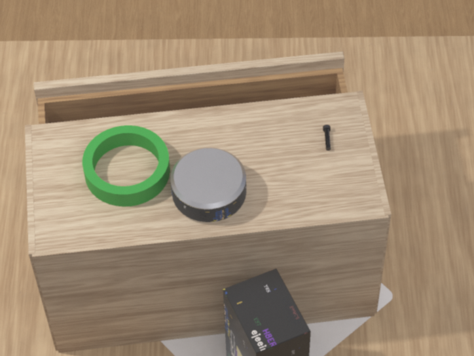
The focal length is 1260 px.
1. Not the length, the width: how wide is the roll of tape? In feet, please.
Approx. 0.3ft
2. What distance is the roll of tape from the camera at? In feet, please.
Approx. 4.8ft
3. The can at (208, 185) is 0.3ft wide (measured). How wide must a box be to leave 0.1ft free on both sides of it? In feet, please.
0.5ft
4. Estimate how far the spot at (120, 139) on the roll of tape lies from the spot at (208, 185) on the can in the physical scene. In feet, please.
Approx. 0.5ft
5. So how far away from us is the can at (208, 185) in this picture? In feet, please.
Approx. 5.1ft
